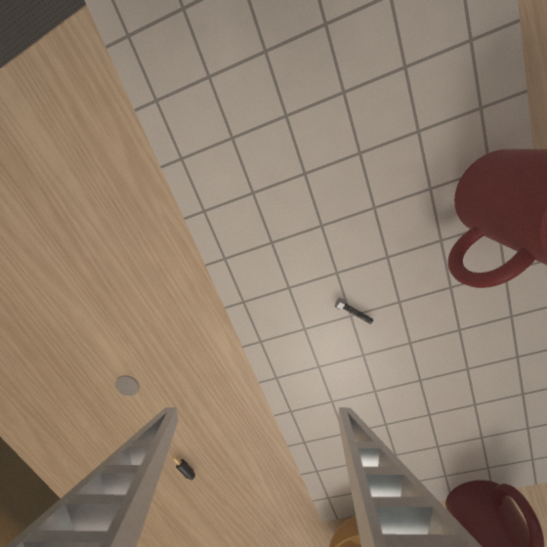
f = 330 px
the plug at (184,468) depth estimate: 0.38 meters
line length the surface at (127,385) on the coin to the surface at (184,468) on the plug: 0.12 meters
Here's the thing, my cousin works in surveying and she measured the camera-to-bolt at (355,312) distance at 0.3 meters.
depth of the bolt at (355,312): 0.3 meters
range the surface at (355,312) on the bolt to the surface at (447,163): 0.14 meters
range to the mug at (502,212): 0.2 meters
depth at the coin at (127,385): 0.35 meters
